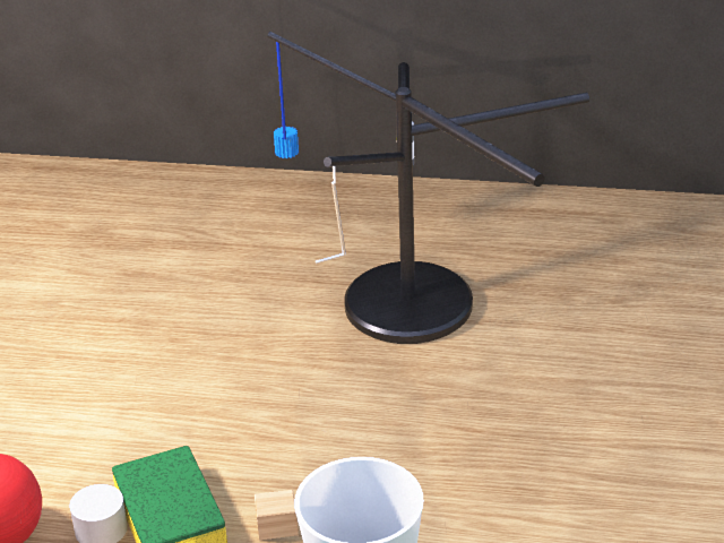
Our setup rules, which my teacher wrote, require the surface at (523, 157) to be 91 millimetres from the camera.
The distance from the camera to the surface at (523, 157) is 1603 millimetres.
